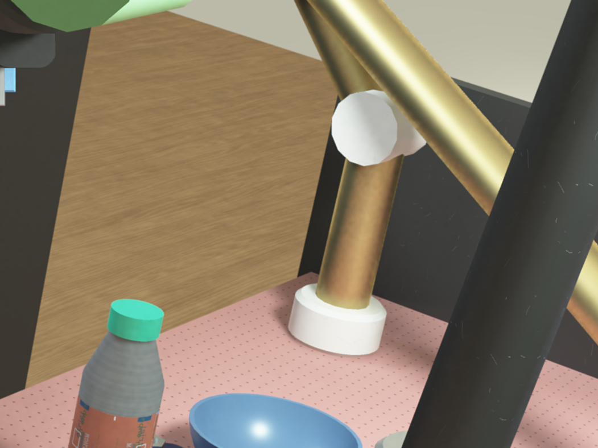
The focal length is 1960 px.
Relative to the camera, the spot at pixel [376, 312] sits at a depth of 150.3 centimeters.
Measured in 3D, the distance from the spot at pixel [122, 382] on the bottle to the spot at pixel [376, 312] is 44.2 centimeters.
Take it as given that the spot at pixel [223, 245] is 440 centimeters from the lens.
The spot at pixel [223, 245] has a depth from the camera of 440 centimeters.
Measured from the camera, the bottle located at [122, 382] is 117.6 centimeters away.
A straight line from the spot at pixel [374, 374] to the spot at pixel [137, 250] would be 268.2 centimeters long.
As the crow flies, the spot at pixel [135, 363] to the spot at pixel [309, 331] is 44.5 centimeters.
